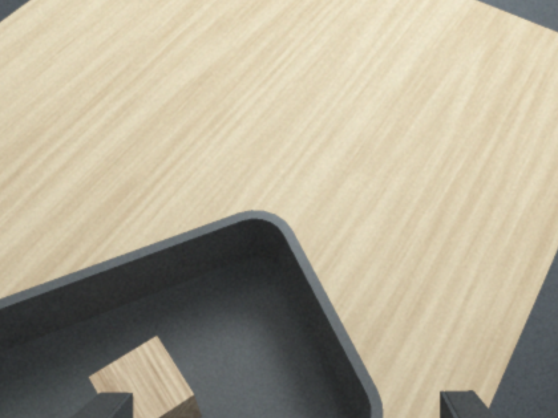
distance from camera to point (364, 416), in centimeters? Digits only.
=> 25
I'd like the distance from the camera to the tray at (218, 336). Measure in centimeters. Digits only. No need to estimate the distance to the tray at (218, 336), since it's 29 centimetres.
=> 29
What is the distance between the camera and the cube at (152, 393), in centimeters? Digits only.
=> 25
